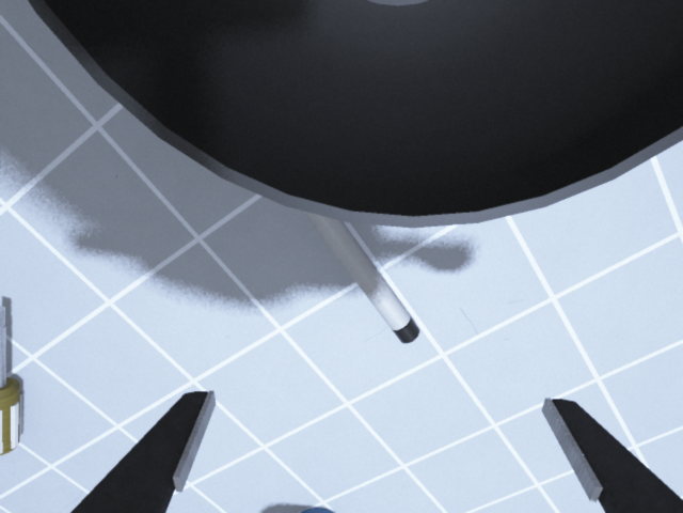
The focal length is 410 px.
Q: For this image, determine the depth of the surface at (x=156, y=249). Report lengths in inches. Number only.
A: 7
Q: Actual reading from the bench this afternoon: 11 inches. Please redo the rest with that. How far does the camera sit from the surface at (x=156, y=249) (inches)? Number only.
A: 11
